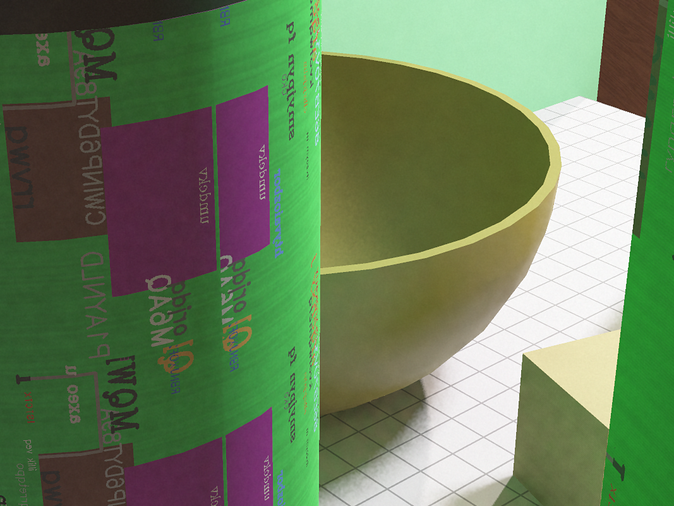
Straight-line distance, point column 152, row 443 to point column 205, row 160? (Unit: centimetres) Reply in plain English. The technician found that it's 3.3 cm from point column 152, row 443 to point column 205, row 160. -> The segment joining point column 152, row 443 and point column 205, row 160 has a length of 3.3 cm.
